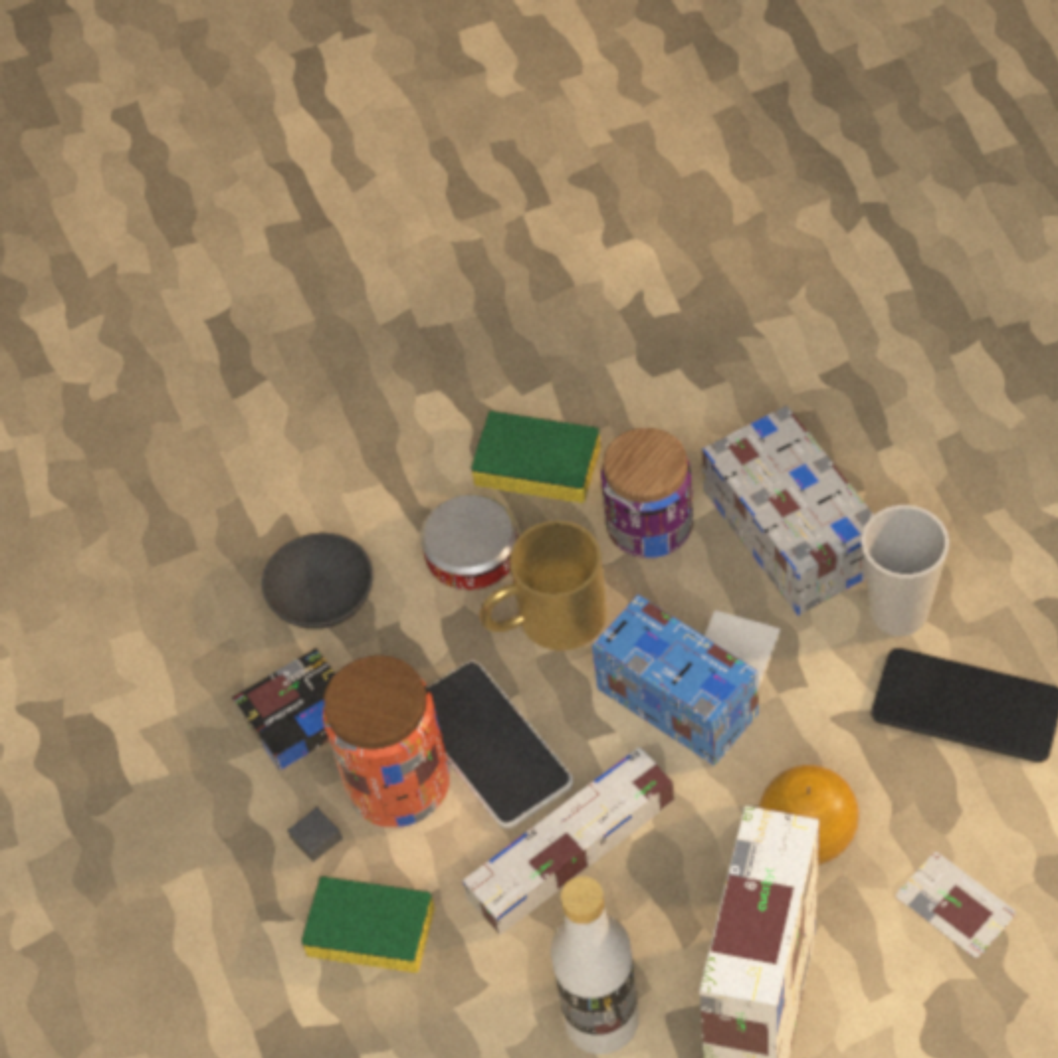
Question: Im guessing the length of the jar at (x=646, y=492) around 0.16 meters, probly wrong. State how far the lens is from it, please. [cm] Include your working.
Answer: Real span ≈ 11.7 cm
Endpoints: (642, 428), (651, 556)
Span in pixels = √((651 − 642)² + (556 − 428)²) = 128 px
Focal length ≈ 2370 px
Distance = focal length × real span / span in pixels = 2370 × 11.7 / 128 = 216.6 cm
